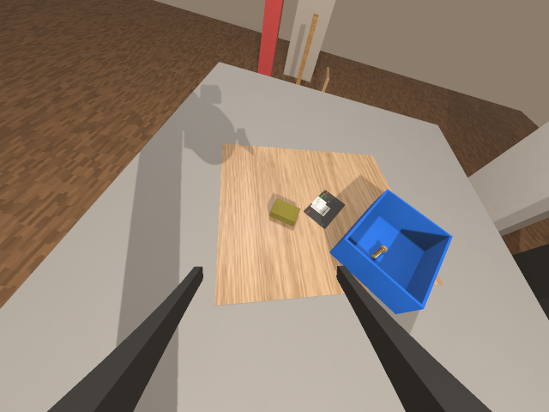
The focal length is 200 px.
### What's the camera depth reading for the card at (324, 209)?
412 millimetres

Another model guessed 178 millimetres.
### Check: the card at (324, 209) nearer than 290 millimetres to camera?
no

